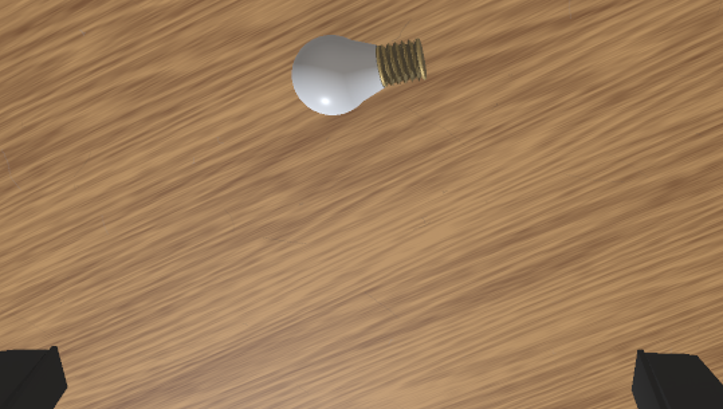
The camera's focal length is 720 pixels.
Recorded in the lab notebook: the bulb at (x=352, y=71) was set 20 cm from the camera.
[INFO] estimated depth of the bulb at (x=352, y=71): 20 cm.
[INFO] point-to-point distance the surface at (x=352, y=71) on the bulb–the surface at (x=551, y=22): 6 cm.
